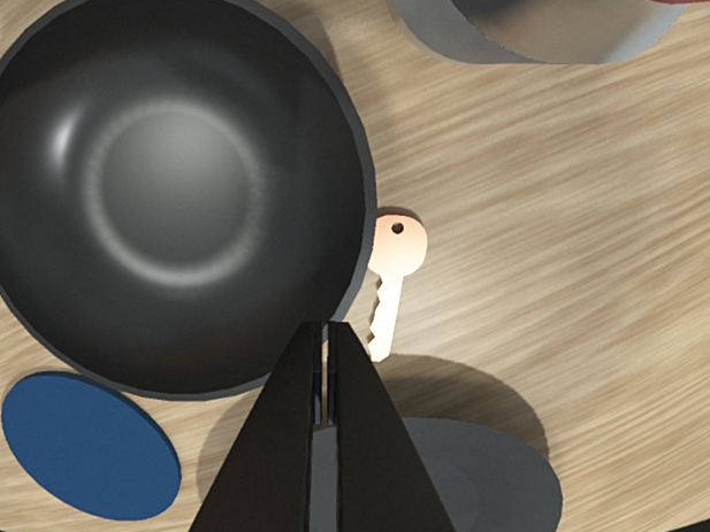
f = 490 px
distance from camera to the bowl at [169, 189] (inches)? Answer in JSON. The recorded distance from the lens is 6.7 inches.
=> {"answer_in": 6.7}
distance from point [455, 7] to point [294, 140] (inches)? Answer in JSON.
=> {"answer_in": 3.4}
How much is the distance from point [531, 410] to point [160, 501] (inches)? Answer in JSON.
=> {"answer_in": 7.9}
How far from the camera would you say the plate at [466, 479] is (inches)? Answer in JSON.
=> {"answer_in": 9.2}
